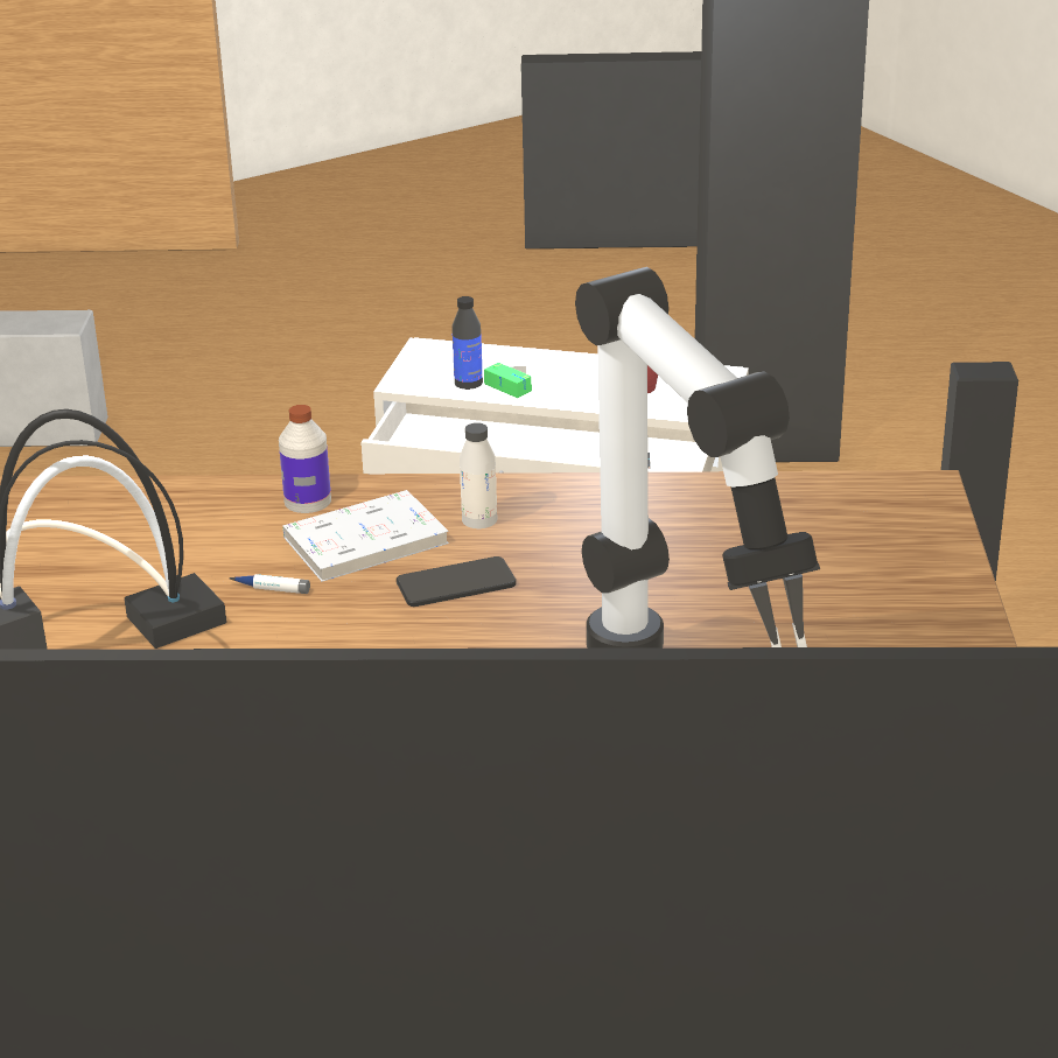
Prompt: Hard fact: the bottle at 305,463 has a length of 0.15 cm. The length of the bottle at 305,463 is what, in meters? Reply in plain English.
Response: I think there's been a mix-up: it looks like 0.15 m, not 0.15 cm.

